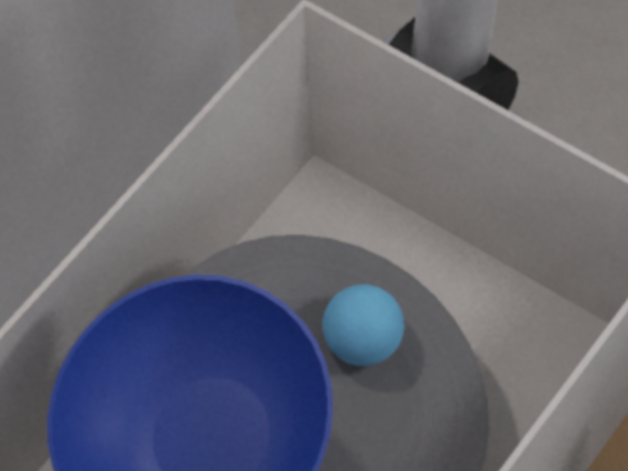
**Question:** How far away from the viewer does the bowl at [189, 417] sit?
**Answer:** 4.3 ft

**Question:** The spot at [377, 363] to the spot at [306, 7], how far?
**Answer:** 0.8 ft

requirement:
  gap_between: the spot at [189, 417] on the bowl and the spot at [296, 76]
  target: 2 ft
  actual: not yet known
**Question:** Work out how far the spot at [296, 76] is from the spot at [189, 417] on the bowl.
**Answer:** 0.9 ft

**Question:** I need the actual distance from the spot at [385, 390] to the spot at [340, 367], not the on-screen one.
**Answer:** 0.1 ft

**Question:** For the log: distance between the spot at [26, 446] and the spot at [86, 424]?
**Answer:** 0.4 ft

